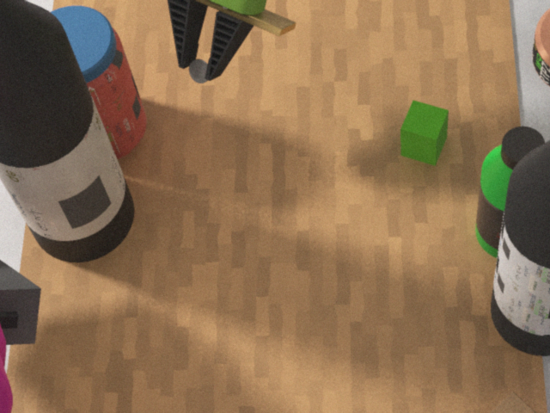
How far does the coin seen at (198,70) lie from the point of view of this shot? Roughly 38 inches.
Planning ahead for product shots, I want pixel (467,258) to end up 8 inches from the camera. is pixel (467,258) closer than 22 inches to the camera No.
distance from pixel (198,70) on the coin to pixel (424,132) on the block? Roughly 7 inches.
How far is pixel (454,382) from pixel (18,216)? Roughly 15 inches.
